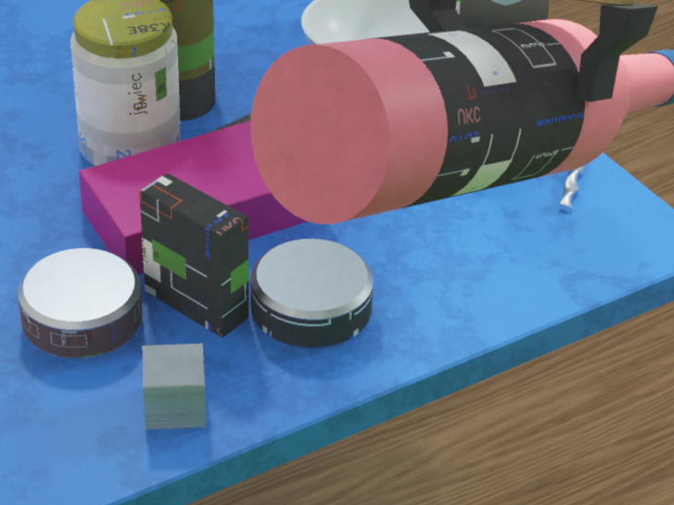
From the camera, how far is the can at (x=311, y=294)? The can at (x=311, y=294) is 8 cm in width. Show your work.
True size ≈ 8.0 cm (your figure)
Endpoints: (250, 293), (372, 293)
Size in pixels = 372 - 250 = 122 px
Focal length ≈ 1650 px
Distance from the camera = focal length · true size / size in pixels = 1650 · 8.0 / 122 = 108.2 cm
